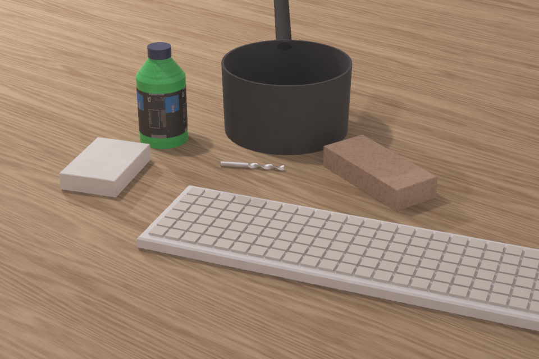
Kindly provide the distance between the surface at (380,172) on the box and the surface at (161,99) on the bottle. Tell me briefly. Around 29.3 centimeters.
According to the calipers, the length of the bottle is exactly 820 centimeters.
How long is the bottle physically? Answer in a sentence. 820 centimeters can't be right. It looks like about 13.6 centimeters.
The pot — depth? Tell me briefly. Estimated at 124.2 centimeters.
